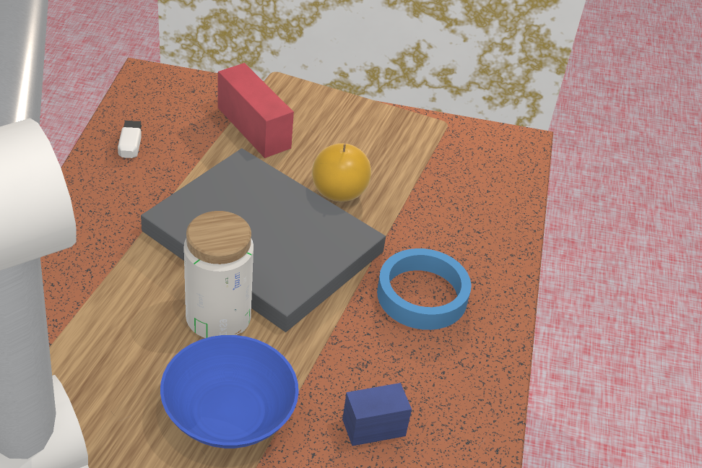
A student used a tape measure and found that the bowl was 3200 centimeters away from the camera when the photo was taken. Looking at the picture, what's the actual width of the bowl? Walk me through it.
3200 centimeters can't be right, so I'll go by the picture.
Distance from the camera ≈ 98.0 cm
Opposite edges: (160, 391), (298, 391)
Apparent size = 298 - 160 = 138 px
Focal length ≈ 1040 px
Real size = distance from the camera × apparent size / focal length = 98.0 × 138 / 1040 = 13.0 cm
